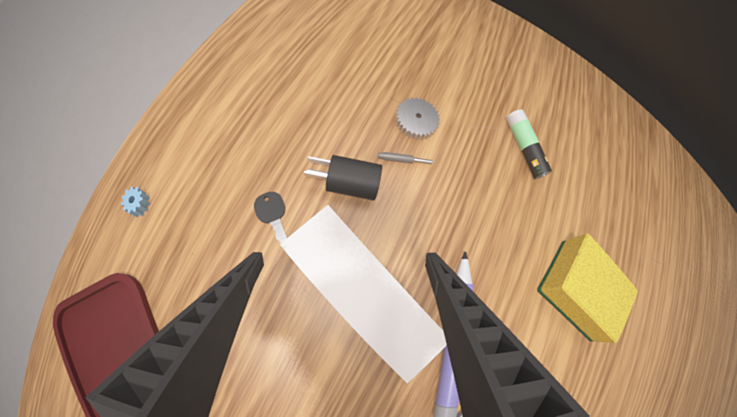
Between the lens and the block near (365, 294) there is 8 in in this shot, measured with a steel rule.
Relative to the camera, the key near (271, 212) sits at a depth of 10 in.
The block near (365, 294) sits 8 in from the camera.
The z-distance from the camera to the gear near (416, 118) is 11 in.
